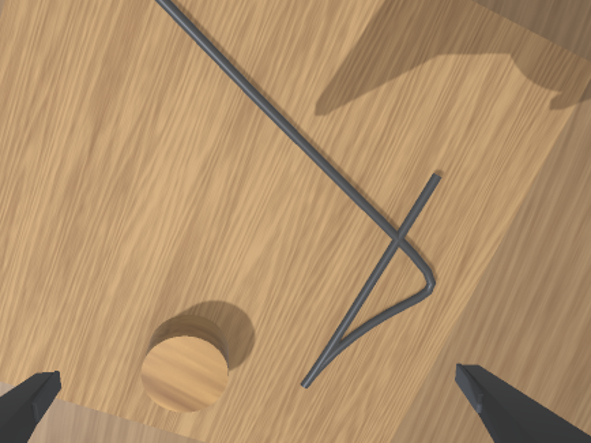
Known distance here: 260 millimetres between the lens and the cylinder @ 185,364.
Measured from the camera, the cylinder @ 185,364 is 260 millimetres away.
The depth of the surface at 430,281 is 287 millimetres.
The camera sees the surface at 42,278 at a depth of 266 millimetres.
